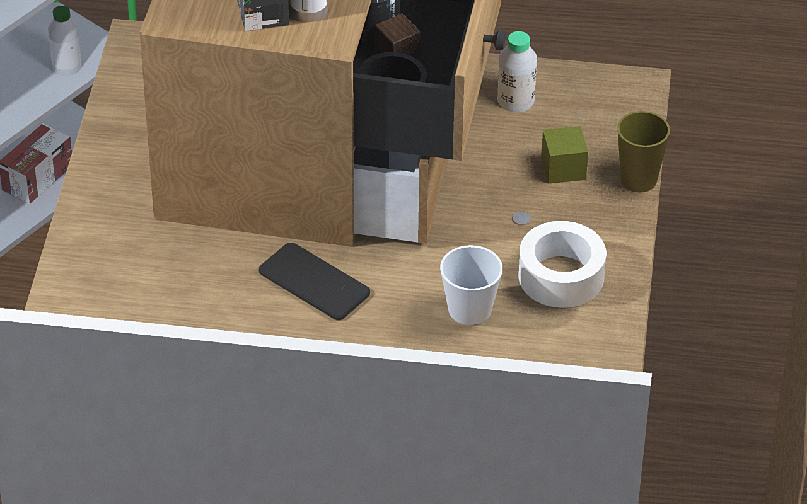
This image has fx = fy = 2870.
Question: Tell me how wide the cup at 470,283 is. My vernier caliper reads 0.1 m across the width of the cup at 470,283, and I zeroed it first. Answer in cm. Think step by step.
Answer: Real size = 10.0 cm (your figure)
No estimate is needed, so the answer is 10.0 cm.
